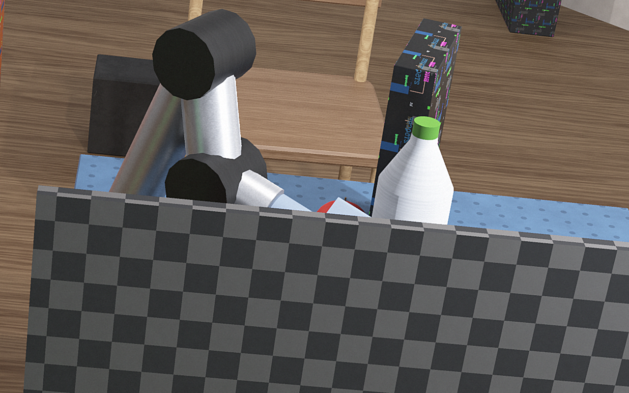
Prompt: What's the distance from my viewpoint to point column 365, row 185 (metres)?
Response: 2.41 m

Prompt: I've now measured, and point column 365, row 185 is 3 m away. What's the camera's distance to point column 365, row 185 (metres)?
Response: 3 m

